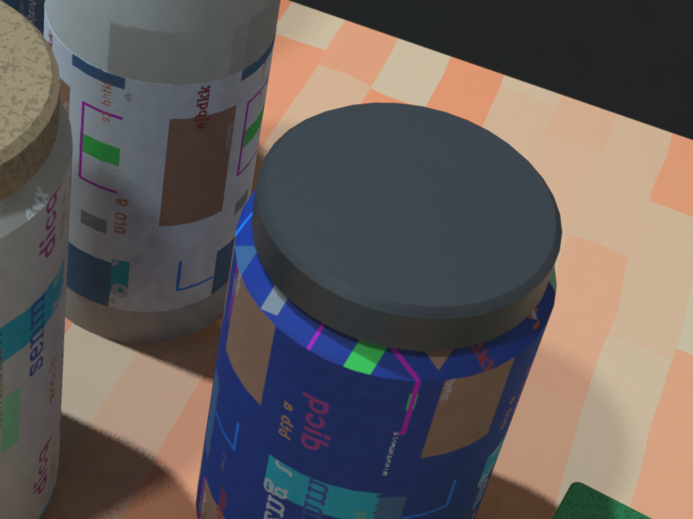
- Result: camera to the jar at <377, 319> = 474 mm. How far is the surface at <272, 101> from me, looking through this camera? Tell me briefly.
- The depth is 813 mm.
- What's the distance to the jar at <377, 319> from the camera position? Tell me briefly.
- The answer is 474 mm.
